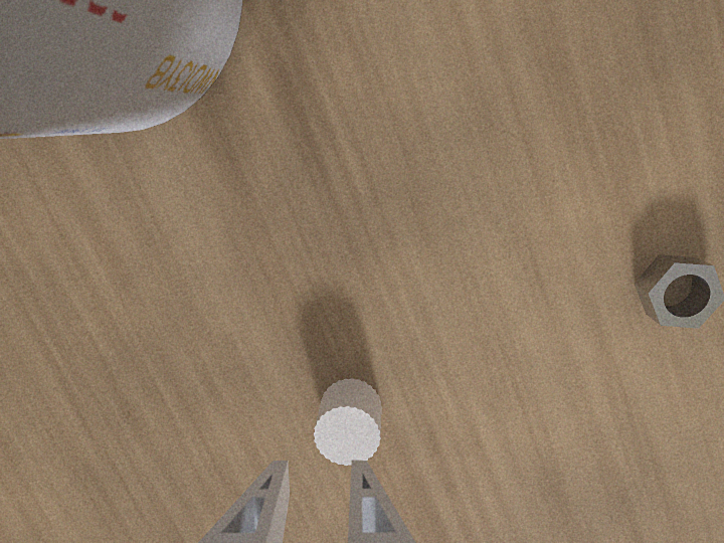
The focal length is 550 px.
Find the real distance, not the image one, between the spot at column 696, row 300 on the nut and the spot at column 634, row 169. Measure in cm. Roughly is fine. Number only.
4
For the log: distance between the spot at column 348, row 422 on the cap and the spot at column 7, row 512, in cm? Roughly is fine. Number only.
12
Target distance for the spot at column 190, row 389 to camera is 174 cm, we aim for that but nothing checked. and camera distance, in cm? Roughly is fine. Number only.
16
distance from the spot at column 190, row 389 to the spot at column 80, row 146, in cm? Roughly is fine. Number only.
7
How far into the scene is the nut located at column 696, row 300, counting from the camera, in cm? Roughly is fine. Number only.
14
